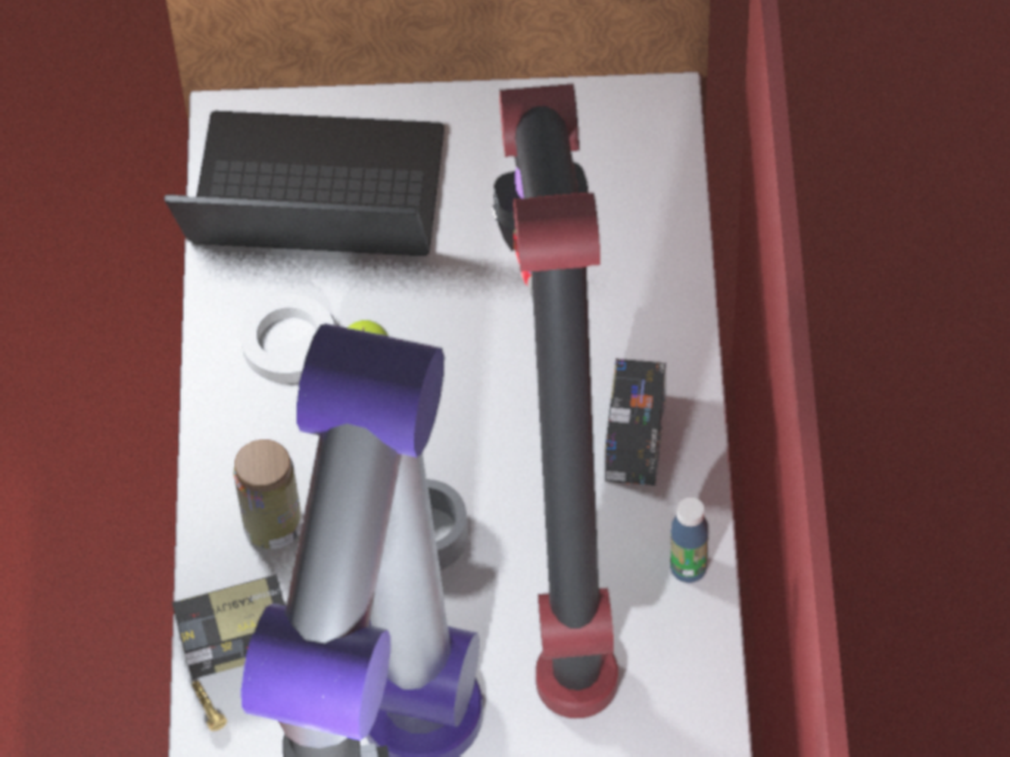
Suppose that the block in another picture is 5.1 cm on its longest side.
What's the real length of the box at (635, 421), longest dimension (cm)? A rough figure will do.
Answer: 15 cm
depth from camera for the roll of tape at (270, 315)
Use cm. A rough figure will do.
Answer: 404 cm
